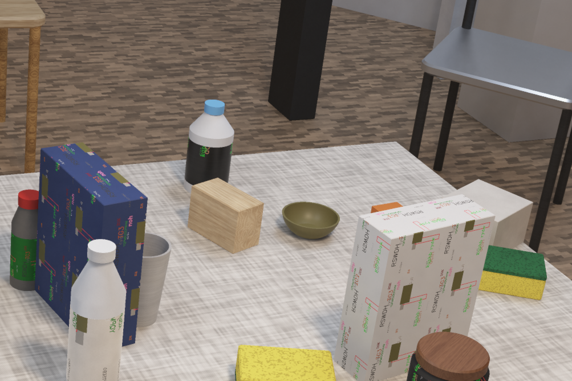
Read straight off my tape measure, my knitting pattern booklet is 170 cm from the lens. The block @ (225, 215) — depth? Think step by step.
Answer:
Real size ~ 11.3 cm
Endpoints: (190, 196), (259, 234)
Size in pixels = sqrt((259 - 190)**2 + (234 - 196)**2) = 79 px
Focal length ~ 1240 px
Depth = focal length * real size / size in pixels = 1240 * 11.3 / 79 = 177.4 cm
